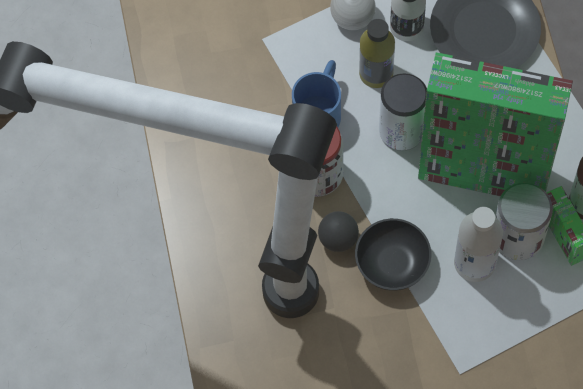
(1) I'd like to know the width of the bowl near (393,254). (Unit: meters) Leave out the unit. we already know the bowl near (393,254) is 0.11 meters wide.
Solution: 0.11
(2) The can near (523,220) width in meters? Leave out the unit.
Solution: 0.07
